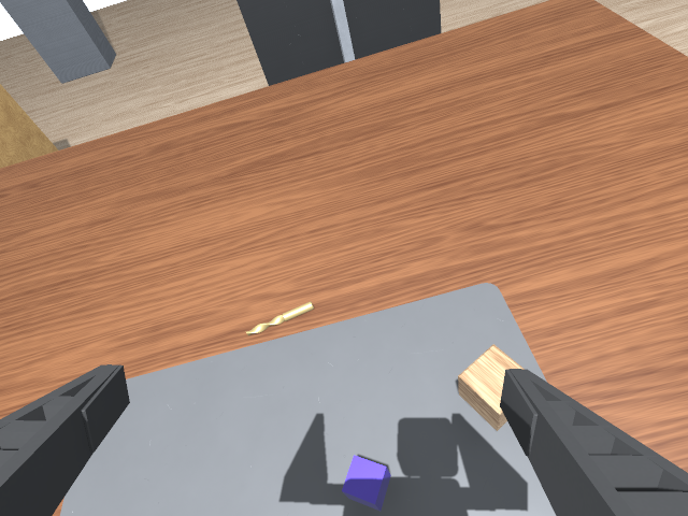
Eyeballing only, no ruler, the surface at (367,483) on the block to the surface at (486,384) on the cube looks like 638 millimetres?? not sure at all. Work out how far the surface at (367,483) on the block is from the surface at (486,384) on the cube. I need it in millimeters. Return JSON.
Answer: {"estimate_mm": 126}
